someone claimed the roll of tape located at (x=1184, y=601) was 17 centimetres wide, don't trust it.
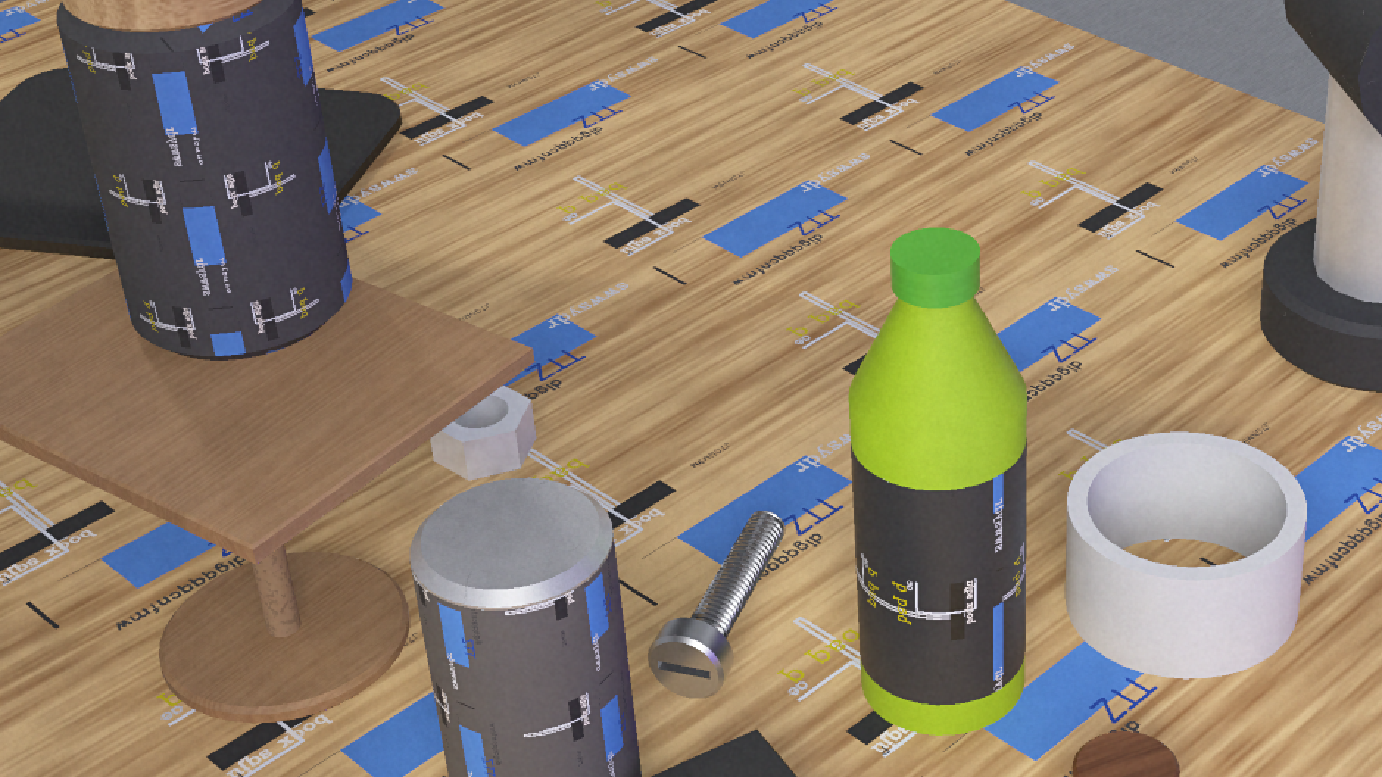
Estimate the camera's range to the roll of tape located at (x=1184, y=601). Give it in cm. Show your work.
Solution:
Actual span ~ 8.8 cm
Opposite edges: (1066, 554), (1303, 554)
Span in pixels = 1303 - 1066 = 237 px
Focal length ~ 2350 px
Depth = focal length * actual span / span in pixels = 2350 * 8.8 / 237 = 87.3 cm
